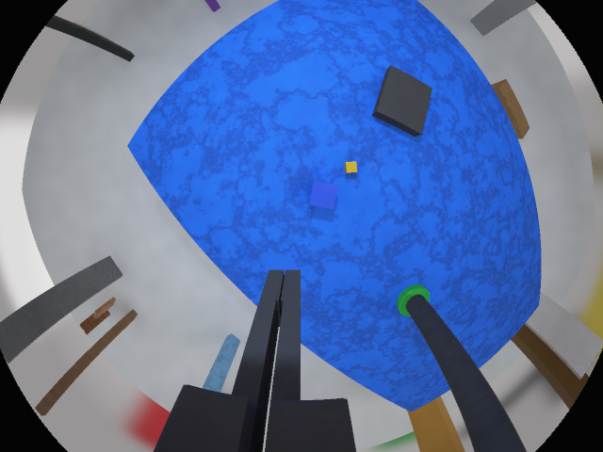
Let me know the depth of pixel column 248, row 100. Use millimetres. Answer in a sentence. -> I'd estimate 353 millimetres.
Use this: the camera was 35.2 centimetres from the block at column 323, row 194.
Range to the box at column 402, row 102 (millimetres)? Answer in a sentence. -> It's 311 millimetres away.
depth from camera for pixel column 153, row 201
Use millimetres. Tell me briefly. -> Depth: 1065 millimetres.
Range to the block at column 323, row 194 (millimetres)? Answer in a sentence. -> It's 352 millimetres.
